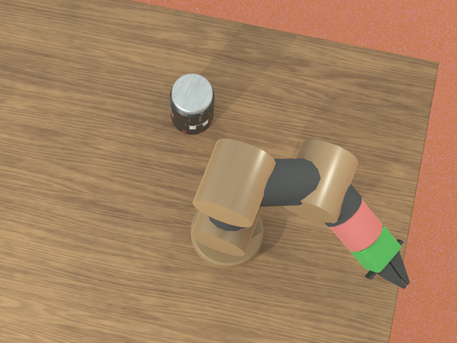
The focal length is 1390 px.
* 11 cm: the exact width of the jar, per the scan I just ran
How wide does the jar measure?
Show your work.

True size = 11.0 cm (as stated)
No estimate is needed, so the answer is 11.0 cm.
